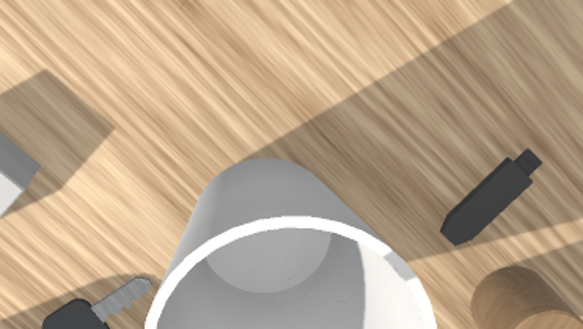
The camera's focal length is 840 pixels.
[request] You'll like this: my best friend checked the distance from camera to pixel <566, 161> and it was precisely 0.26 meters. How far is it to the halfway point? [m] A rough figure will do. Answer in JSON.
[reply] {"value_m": 0.13}
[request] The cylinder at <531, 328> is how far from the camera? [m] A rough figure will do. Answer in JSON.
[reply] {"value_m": 0.24}
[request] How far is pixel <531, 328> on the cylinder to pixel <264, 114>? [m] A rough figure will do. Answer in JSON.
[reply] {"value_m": 0.1}
